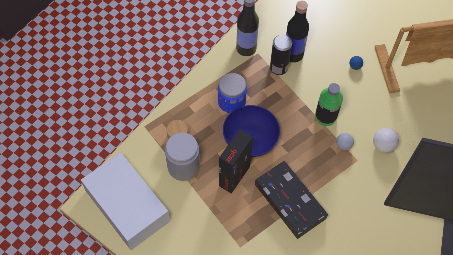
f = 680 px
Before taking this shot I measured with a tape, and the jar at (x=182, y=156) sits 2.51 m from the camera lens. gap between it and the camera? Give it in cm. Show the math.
Depth: about 251.0 cm (as stated)
Answer: 251.0 cm
